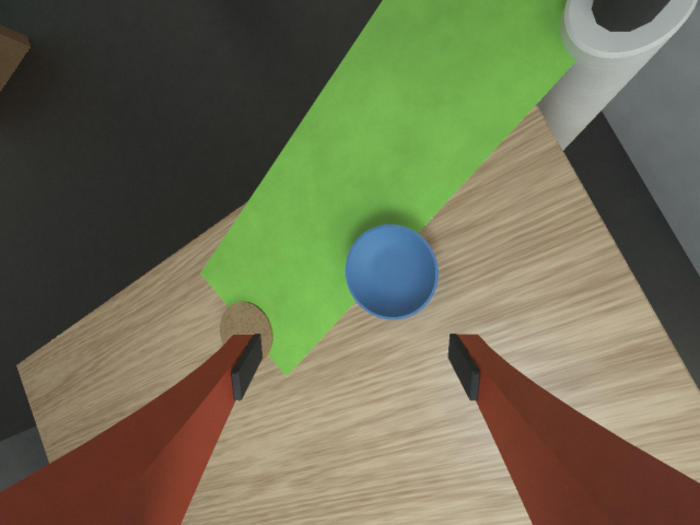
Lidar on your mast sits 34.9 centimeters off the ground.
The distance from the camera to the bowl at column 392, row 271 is 36.8 centimeters.
